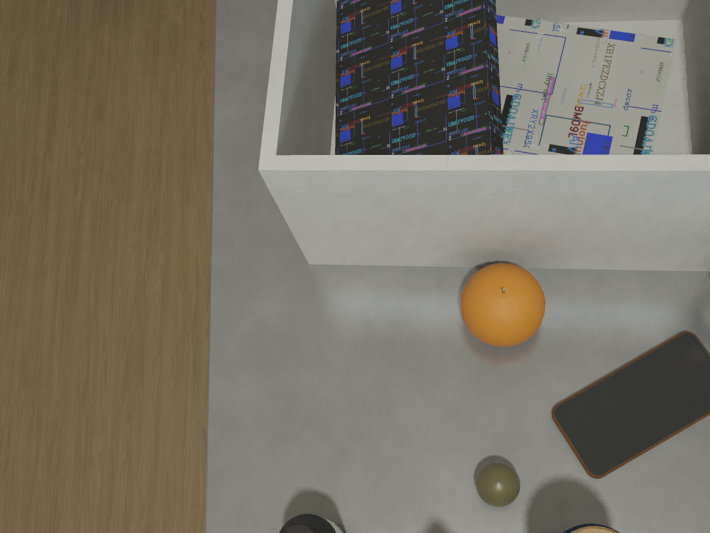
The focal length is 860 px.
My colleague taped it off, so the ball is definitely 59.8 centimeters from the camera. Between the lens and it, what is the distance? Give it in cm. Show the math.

Depth = 59.8 cm, as given
So the depth is 59.8 cm.
